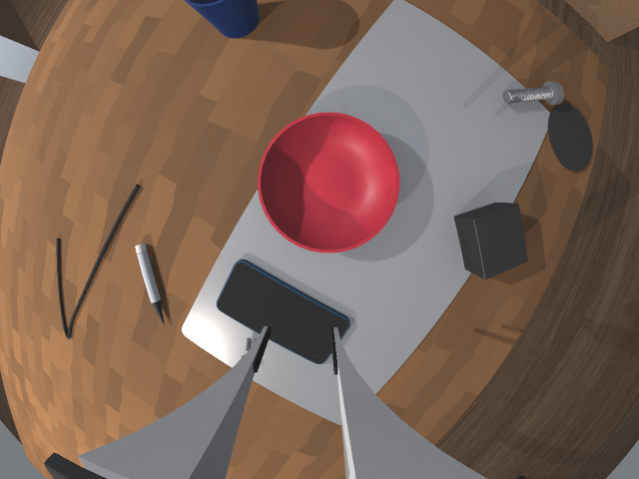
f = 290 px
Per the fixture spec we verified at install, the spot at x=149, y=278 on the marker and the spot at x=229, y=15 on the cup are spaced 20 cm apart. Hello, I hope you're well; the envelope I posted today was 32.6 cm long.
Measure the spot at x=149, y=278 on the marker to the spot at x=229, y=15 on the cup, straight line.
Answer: 20 cm.
